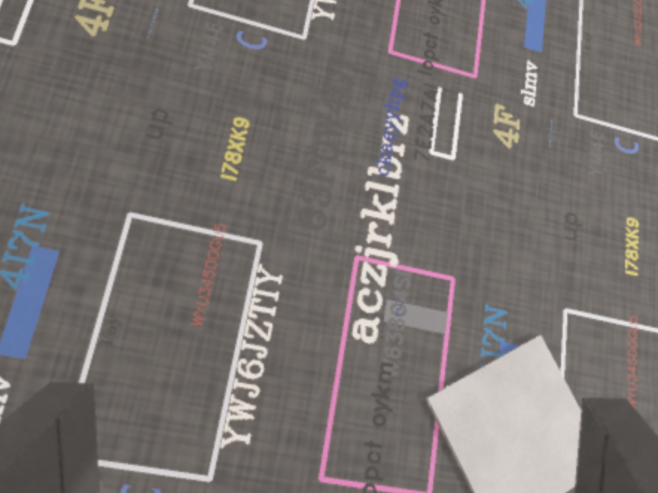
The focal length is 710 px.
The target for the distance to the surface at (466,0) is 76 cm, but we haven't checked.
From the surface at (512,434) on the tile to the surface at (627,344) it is 8.7 cm.
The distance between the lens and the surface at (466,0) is 41.2 cm.
